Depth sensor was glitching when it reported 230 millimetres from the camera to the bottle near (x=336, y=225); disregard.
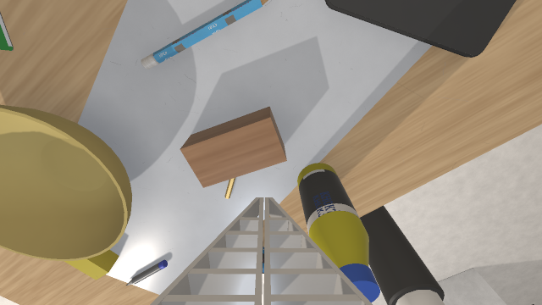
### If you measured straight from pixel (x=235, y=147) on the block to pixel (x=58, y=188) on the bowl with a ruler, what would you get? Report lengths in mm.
232

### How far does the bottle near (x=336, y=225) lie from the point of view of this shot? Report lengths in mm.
186

